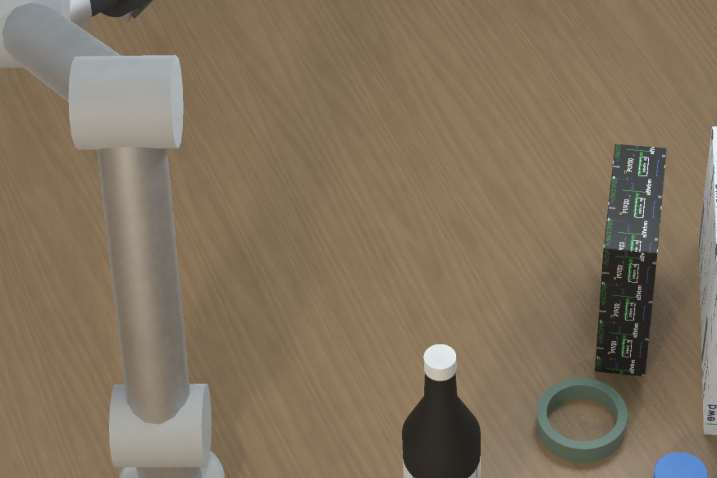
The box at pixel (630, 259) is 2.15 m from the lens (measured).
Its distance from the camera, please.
2.15 m.
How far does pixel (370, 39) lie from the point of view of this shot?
Roughly 2.68 m.
